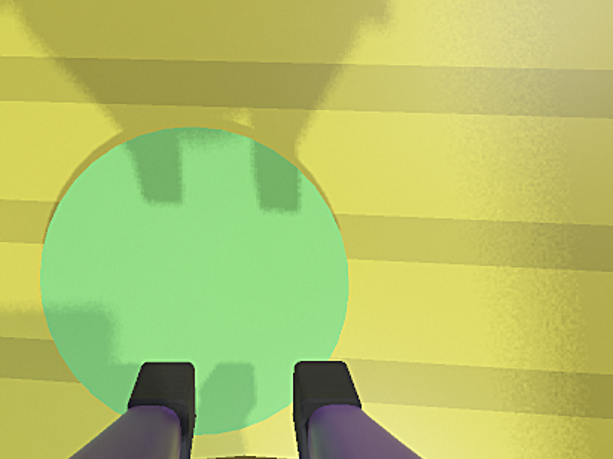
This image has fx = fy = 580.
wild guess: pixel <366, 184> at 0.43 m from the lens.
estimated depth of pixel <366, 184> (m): 0.158
